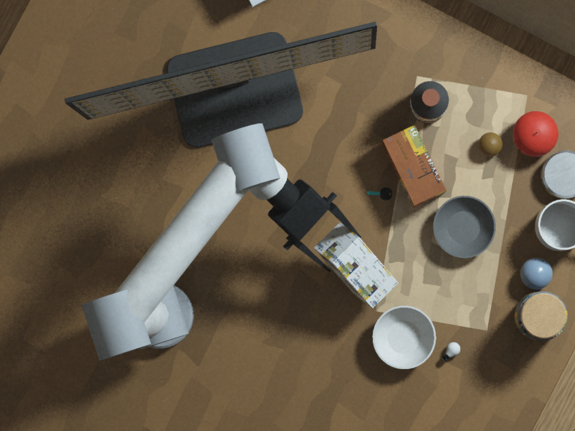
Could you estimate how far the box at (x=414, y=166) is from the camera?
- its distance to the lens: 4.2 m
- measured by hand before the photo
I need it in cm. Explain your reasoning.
Distance: about 420.0 cm (from the question)
There's nothing to calculate: the depth is 420.0 cm.
